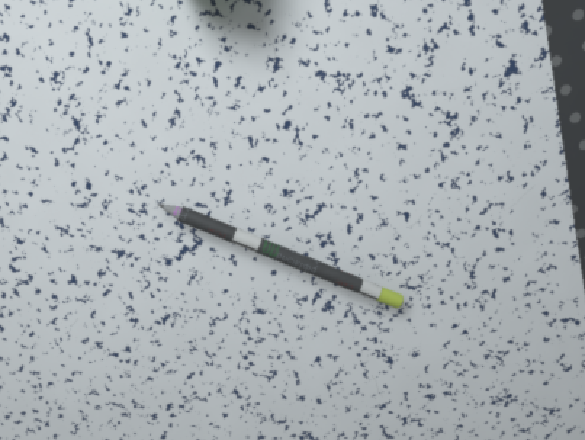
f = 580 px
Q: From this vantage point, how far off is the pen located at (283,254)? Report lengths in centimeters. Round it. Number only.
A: 28
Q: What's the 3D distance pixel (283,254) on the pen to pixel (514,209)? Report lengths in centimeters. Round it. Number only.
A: 11
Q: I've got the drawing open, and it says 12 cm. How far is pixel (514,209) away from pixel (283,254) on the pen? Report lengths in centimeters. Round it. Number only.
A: 12
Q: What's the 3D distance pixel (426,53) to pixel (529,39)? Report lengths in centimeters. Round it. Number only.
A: 5
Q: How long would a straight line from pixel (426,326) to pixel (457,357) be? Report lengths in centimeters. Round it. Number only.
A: 3
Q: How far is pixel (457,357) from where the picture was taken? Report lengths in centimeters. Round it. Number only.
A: 33
